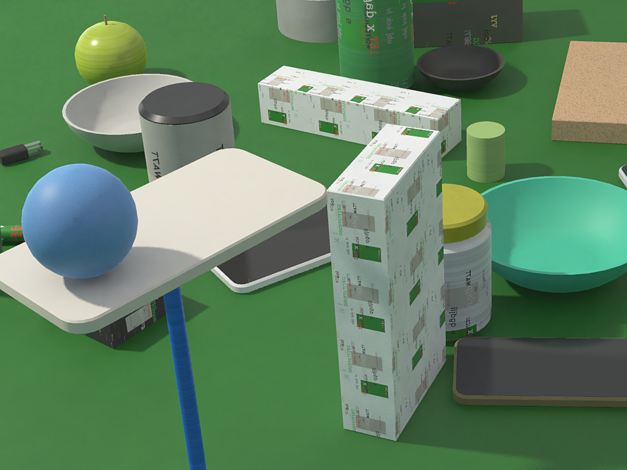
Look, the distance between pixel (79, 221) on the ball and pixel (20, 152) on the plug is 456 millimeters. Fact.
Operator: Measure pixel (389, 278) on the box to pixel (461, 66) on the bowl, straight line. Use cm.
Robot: approximately 42.9cm
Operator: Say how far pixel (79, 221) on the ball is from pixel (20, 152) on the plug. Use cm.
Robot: 45.6cm
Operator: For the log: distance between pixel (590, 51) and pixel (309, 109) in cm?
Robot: approximately 21.4cm
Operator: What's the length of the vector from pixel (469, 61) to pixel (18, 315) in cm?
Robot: approximately 40.4cm
